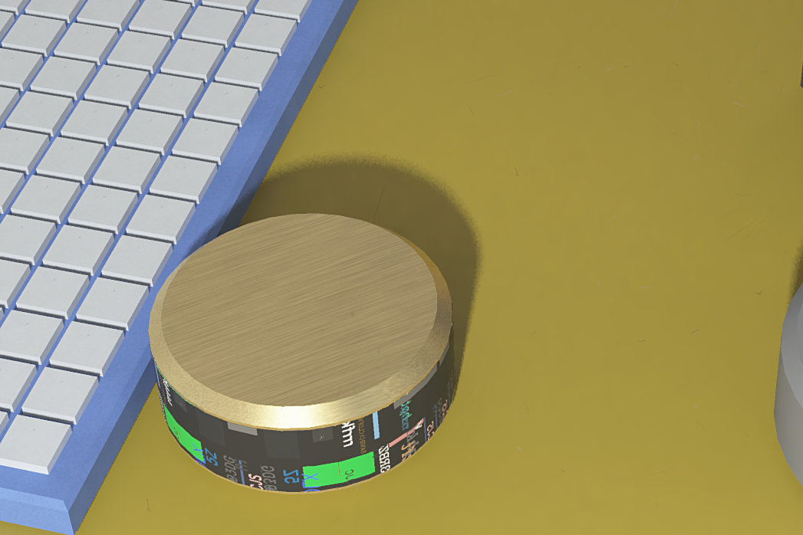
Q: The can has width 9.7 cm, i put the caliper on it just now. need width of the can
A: 9.7 cm.
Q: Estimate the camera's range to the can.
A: About 68.4 cm.
